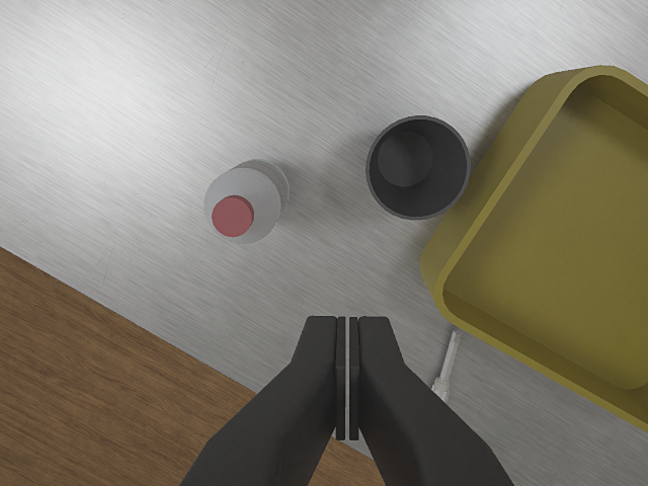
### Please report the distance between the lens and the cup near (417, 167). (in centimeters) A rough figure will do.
50

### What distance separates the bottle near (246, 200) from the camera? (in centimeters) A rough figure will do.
39

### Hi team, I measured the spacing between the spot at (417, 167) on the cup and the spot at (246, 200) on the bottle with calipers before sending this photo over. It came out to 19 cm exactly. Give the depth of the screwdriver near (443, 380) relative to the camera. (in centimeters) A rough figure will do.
55

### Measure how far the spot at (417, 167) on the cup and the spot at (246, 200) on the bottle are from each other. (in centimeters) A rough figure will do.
19

